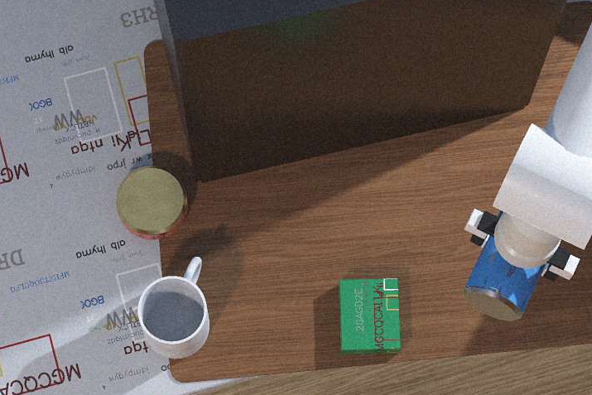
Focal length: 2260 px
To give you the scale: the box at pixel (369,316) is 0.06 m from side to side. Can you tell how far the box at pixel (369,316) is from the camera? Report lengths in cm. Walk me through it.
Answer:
Physical size = 6.0 cm (your figure)
Endpoints: (339, 317), (398, 315)
Apparent size = sqrt((398 - 339)^2 + (317 - 315)^2) = 59 px
Depth = focal length * physical size / apparent size = 2260 * 6.0 / 59 = 229.8 cm
